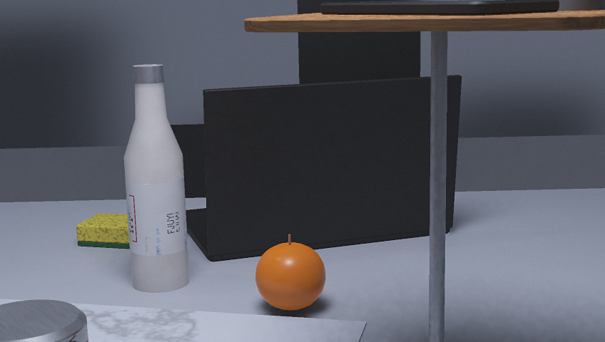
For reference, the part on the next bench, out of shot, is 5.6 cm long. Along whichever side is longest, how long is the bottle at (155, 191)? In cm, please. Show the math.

Depth ≈ 86.1 cm
Edge pixels: (148, 64), (161, 292)
Span in the image = √((161 − 148)² + (292 − 64)²) = 228 px
Focal length ≈ 850 px
True span = depth × span in the image / focal length = 86.1 × 228 / 850 = 23.1 cm
